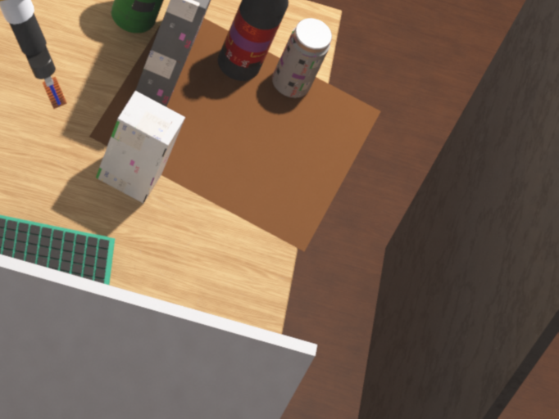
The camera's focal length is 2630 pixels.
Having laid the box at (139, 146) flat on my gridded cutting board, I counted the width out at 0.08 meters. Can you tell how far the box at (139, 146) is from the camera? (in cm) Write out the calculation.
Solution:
Physical span = 8.0 cm (given)
Opposite edges: (112, 133), (166, 160)
Span in pixels = √((166 - 112)² + (160 - 133)²) = 60 px
Depth = focal length × physical span / span in pixels = 2630 × 8.0 / 60 = 350.7 cm
